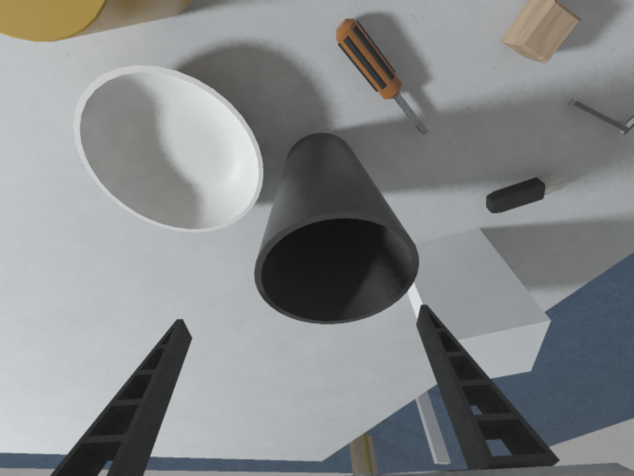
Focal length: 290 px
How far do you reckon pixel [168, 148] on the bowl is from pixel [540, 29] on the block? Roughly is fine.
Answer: Looks like 22 cm.
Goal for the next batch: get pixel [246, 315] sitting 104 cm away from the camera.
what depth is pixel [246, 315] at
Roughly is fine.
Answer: Roughly 32 cm from the viewpoint.
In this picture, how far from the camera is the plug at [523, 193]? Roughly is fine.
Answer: Maybe 22 cm.
